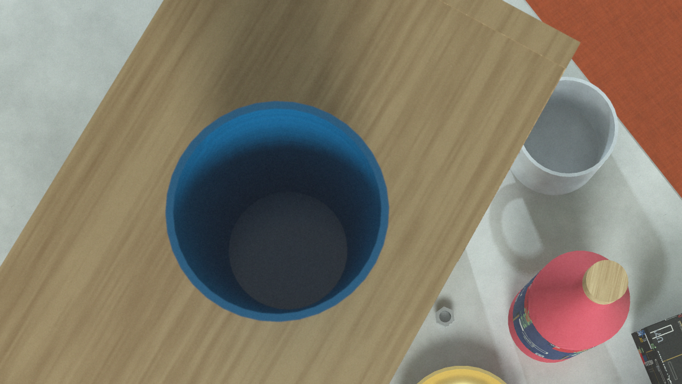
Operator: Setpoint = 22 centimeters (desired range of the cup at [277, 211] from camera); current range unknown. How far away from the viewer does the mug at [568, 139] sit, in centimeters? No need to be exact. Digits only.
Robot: 137
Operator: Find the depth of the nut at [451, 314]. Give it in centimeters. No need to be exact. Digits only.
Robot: 134
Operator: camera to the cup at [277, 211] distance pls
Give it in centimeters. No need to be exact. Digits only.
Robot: 68
